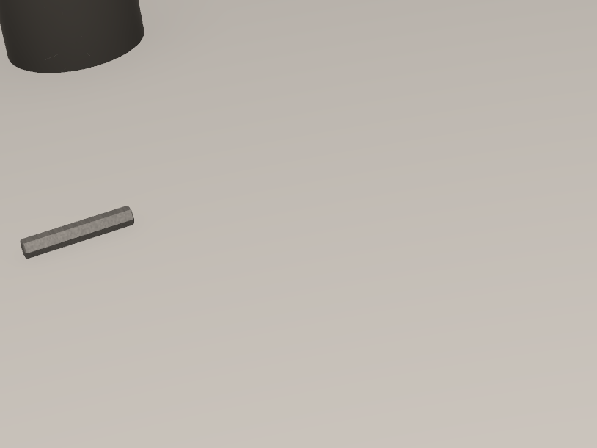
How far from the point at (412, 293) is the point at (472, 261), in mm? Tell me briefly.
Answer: Around 25 mm.
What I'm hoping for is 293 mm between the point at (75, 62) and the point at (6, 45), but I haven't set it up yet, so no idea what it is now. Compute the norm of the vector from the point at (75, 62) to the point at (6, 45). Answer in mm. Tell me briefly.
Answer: roughly 36 mm
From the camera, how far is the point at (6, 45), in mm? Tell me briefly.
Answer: Maybe 739 mm.
